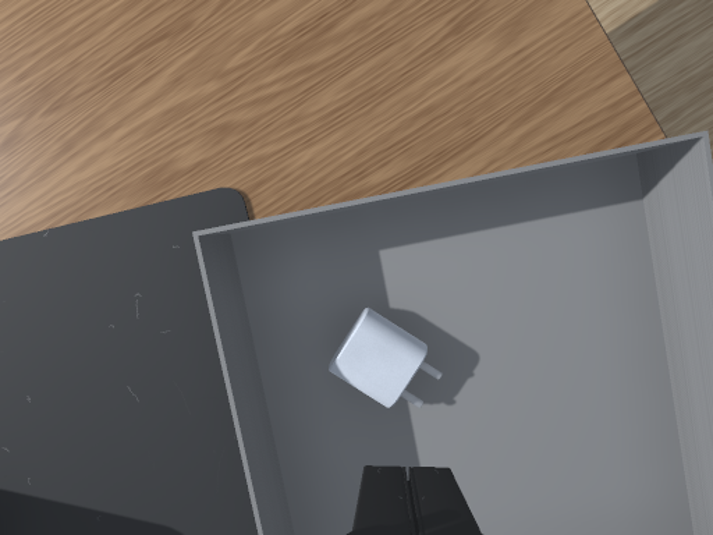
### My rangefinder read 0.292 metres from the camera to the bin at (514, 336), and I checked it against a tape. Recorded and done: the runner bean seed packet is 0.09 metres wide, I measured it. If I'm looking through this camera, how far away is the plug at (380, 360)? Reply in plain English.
The depth is 0.27 metres.

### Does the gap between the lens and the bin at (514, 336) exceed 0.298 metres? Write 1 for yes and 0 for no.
0

